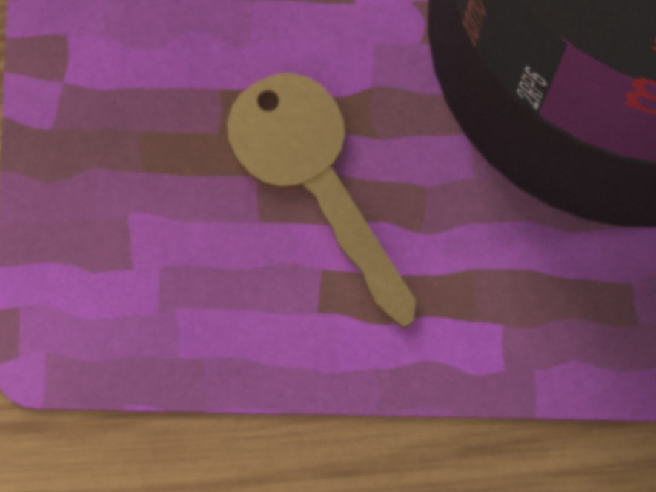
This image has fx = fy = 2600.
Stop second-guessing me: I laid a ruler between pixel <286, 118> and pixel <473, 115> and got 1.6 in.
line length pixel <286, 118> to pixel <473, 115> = 1.6 in.
